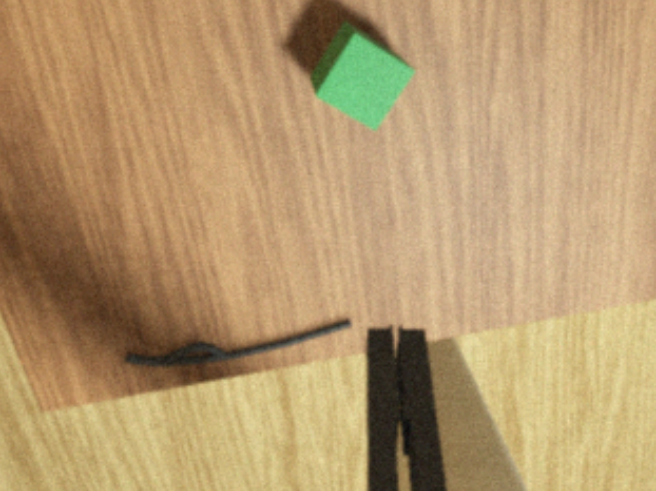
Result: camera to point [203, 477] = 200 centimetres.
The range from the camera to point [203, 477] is 200 centimetres.
